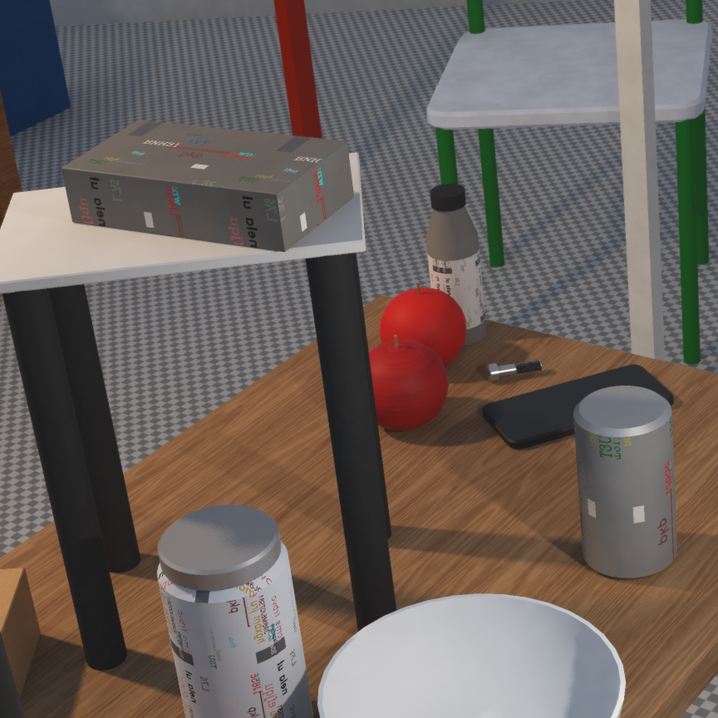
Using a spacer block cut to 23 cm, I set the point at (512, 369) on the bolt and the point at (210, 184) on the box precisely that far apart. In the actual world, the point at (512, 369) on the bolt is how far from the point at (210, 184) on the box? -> 23 cm
